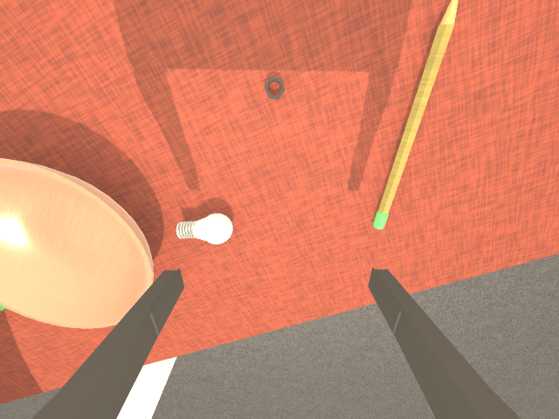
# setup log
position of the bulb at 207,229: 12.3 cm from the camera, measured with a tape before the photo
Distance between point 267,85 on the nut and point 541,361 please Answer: roughly 219.7 cm
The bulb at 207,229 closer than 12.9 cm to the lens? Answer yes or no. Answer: yes
